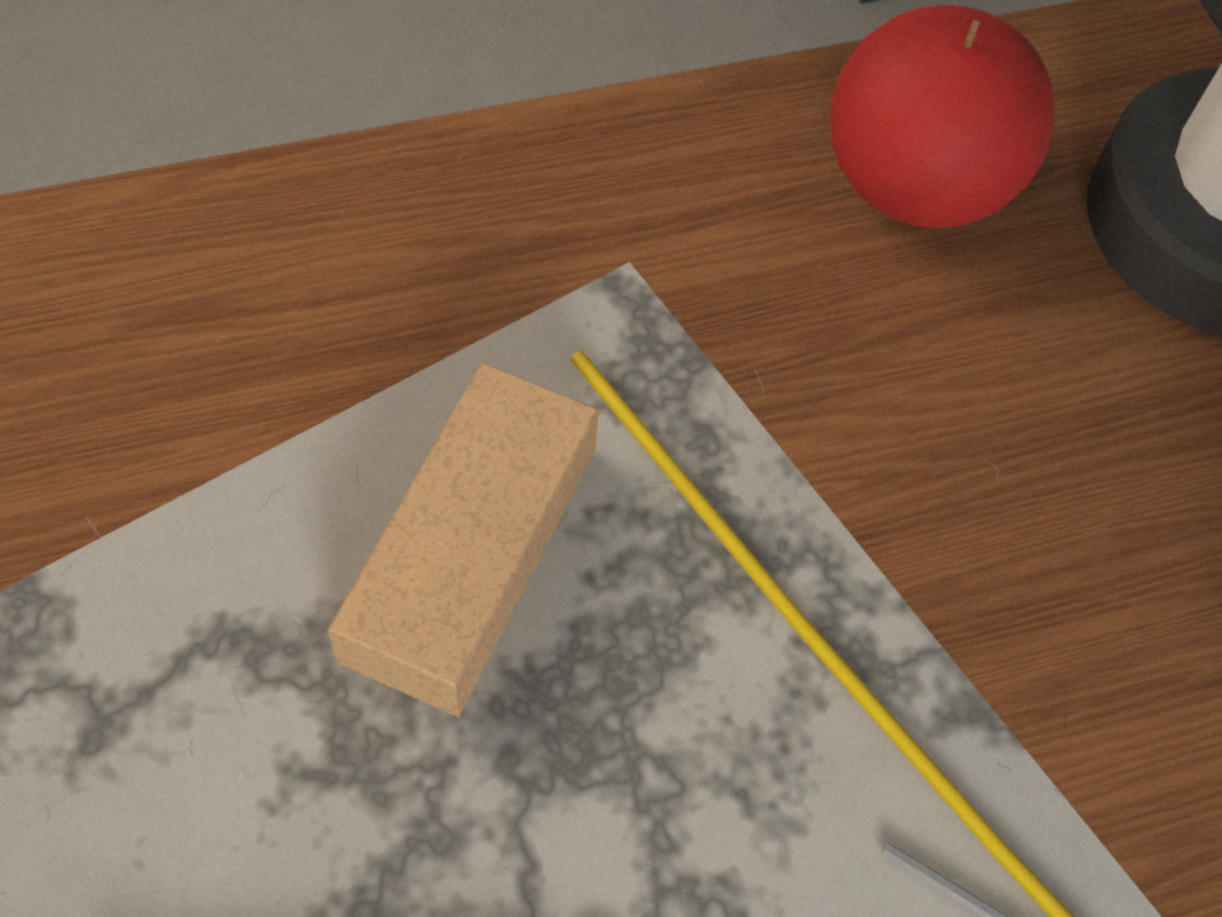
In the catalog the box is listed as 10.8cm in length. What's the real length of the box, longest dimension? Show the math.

Physical size ~ 10.8 cm (given)
Answer: 10.8 cm
